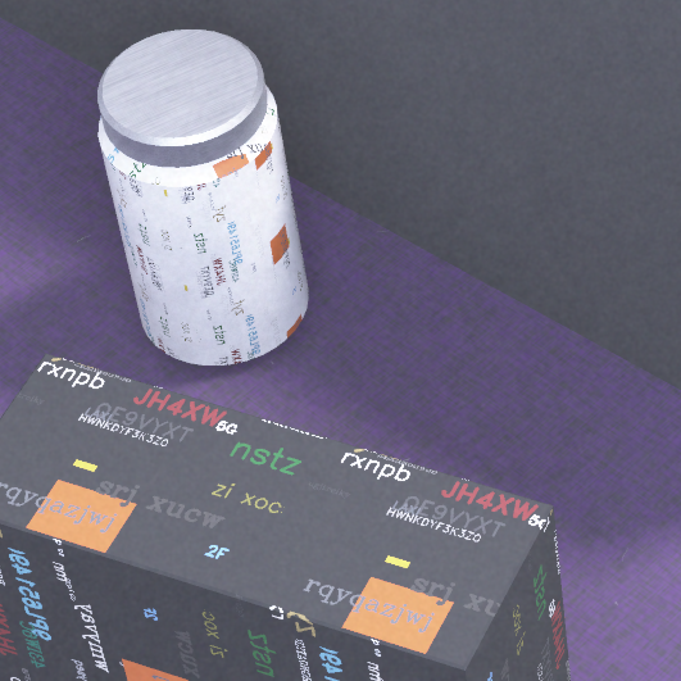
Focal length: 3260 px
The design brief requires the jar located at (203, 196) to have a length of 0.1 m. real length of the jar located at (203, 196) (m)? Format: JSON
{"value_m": 0.131}

